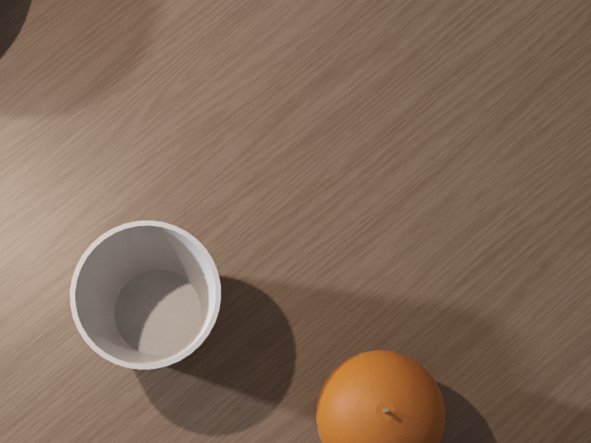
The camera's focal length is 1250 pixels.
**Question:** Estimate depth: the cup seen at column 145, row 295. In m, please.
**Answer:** About 0.788 metres.

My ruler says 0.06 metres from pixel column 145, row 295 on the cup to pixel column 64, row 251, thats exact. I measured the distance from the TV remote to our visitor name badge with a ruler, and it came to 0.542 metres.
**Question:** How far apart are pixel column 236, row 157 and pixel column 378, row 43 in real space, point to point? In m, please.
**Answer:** About 0.123 metres.

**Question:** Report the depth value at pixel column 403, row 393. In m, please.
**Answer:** About 0.718 metres.

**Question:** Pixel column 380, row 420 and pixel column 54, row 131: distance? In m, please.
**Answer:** About 0.29 metres.

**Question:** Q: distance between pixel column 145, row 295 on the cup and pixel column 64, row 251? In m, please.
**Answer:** 0.06 metres.

